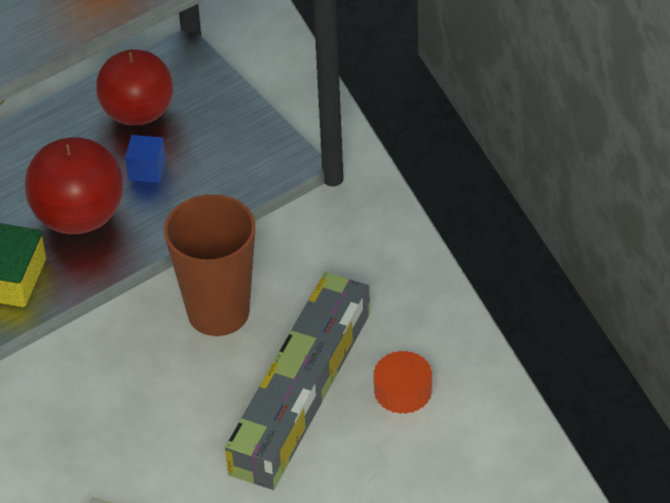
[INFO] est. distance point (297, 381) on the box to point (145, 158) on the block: 0.28 meters
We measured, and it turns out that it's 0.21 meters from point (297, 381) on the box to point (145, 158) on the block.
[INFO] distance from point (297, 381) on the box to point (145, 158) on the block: 0.21 meters
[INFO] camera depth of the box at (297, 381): 1.5 meters
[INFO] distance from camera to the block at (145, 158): 1.62 meters
